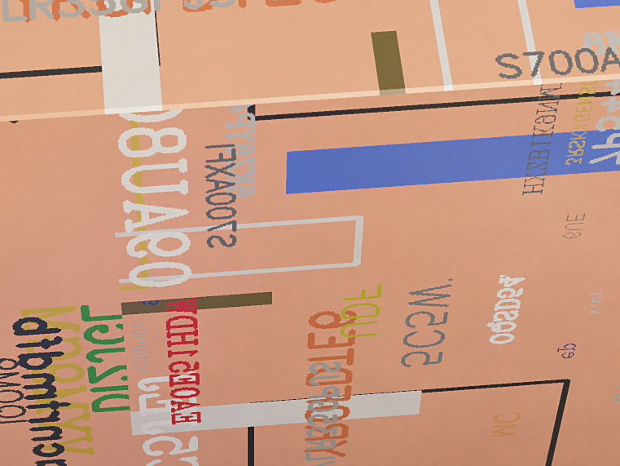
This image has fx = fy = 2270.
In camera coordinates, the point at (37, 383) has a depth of 57 centimeters.
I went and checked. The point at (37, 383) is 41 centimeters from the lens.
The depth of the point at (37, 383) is 41 centimeters.
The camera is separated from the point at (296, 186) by 37 centimeters.
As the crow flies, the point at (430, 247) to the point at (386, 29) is 5 centimeters.
